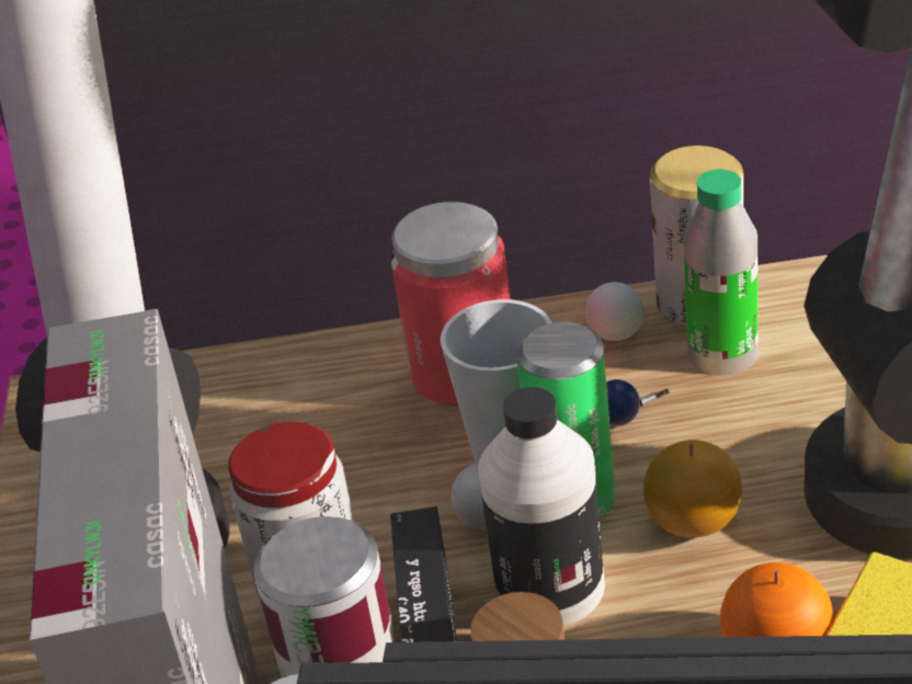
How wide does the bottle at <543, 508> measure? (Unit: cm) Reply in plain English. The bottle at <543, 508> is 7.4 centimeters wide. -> 7.4 centimeters
